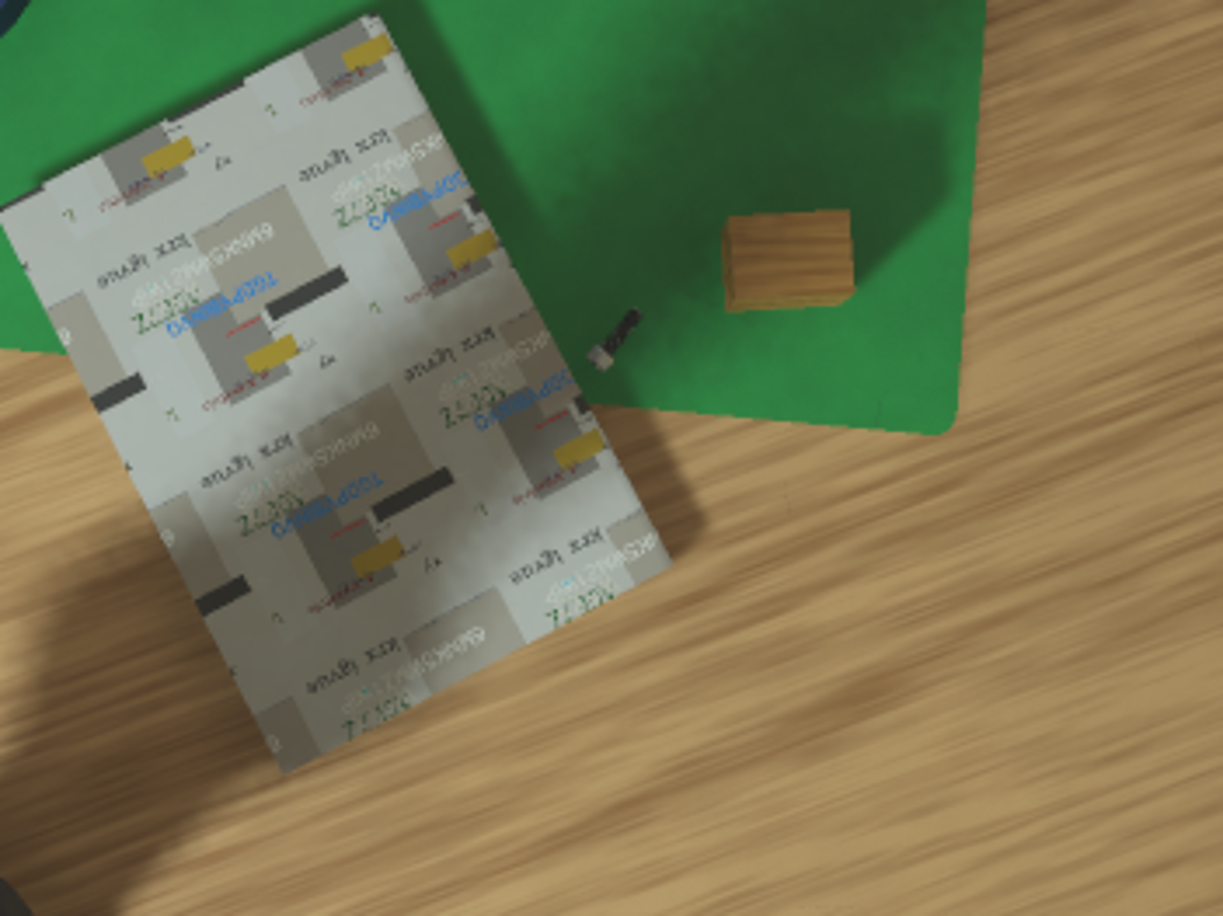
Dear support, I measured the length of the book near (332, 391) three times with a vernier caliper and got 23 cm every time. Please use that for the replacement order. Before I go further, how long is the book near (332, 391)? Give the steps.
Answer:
Physical size ≈ 23.0 cm (given)
Answer: 23.0 cm
